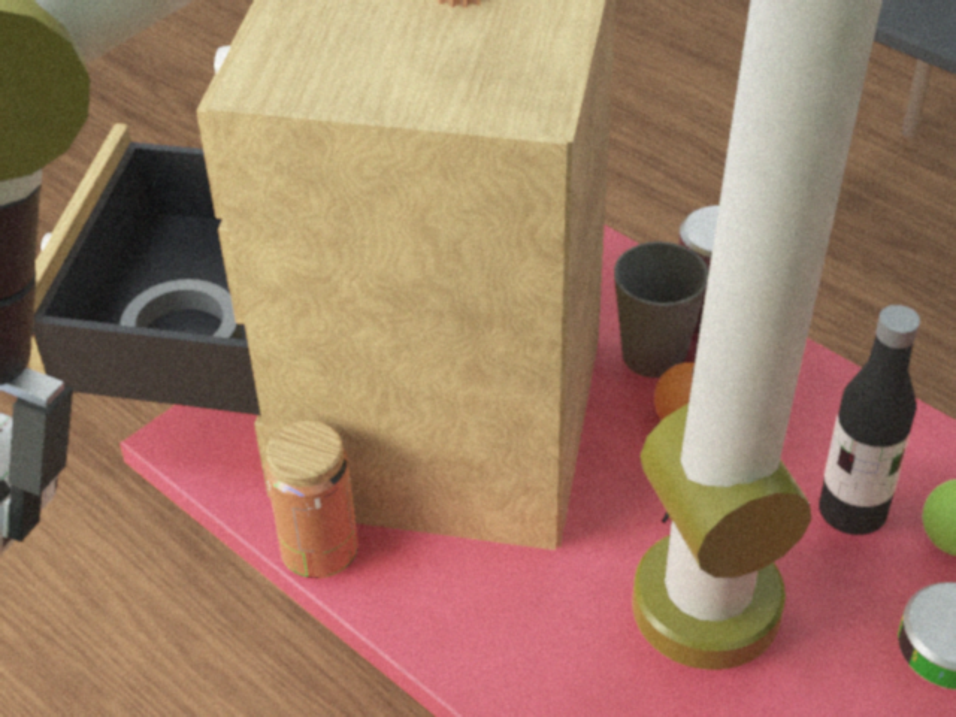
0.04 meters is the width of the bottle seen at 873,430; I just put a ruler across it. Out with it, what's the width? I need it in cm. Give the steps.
Physical size = 4.0 cm, as given
There's nothing to calculate: the width is 4.0 cm.
